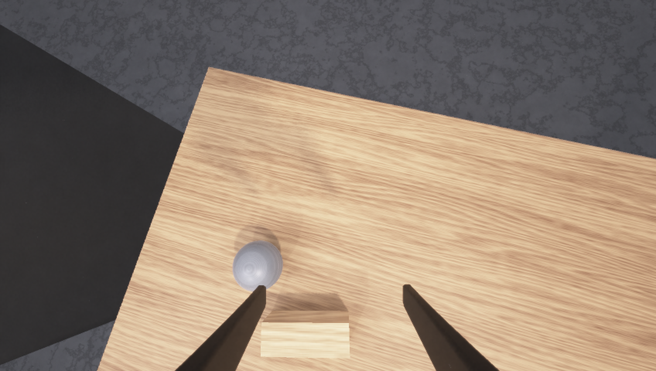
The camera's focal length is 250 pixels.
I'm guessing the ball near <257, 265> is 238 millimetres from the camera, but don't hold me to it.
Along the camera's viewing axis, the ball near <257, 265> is 201 millimetres out.
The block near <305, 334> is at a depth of 200 millimetres.
